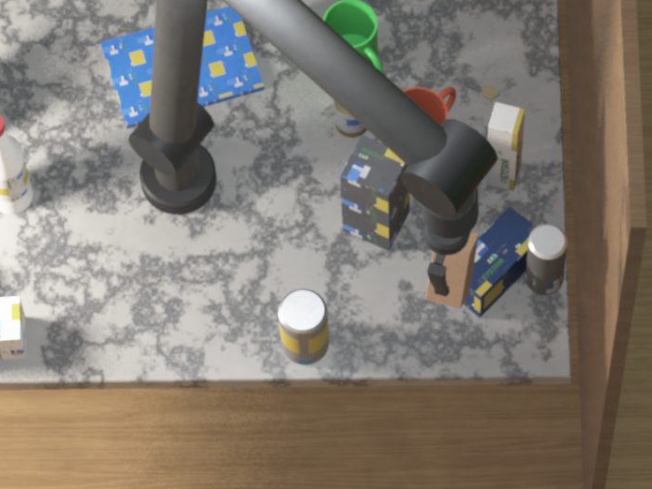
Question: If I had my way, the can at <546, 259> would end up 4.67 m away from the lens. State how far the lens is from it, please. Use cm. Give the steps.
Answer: True span ≈ 5.1 cm
Edge pixels: (527, 257), (565, 261)
Apparent span = √((565 − 527)² + (261 − 257)²) = 38 px
Focal length ≈ 3240 px
Distance = focal length × true span ÷ apparent span = 3240 × 5.1 ÷ 38 = 434.8 cm
